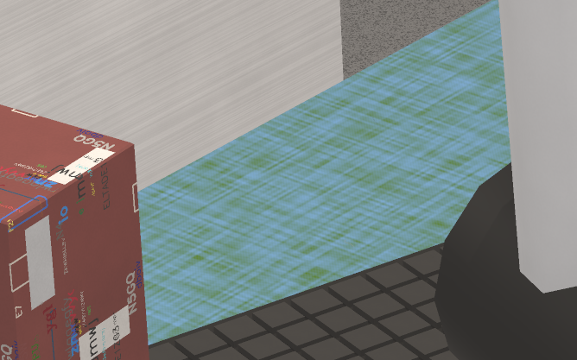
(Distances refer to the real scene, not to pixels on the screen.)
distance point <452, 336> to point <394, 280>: 0.27 meters
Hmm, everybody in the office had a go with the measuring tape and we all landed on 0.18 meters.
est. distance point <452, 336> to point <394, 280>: 0.18 meters
